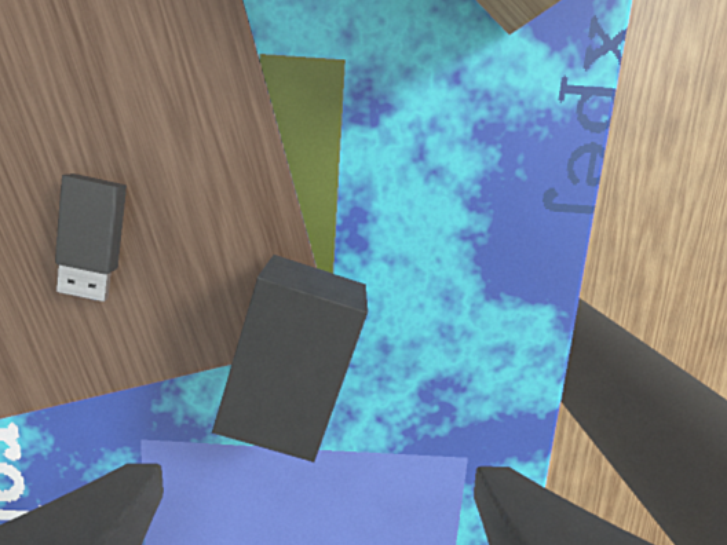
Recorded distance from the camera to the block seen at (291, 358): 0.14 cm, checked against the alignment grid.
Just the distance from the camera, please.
Roughly 0.141 m. The 0.14 cm figure must have the wrong number or unit.
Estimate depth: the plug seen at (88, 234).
0.154 m.
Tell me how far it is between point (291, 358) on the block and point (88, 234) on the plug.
0.07 m.
